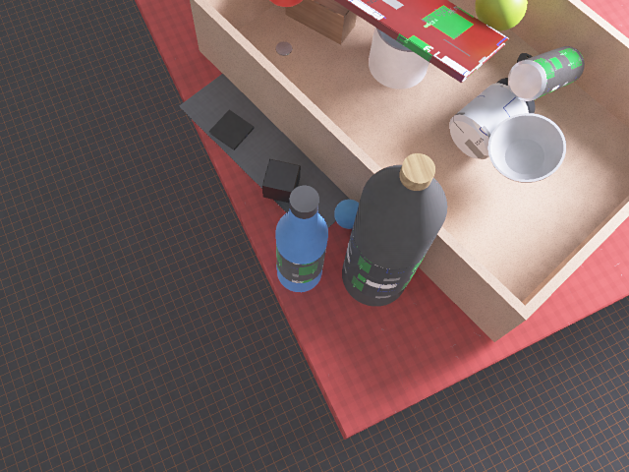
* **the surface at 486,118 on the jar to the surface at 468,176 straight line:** 90 mm
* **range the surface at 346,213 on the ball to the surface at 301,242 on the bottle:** 163 mm
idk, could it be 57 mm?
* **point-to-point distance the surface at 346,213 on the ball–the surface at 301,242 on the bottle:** 163 mm
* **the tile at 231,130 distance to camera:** 946 mm
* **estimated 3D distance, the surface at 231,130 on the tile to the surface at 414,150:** 263 mm
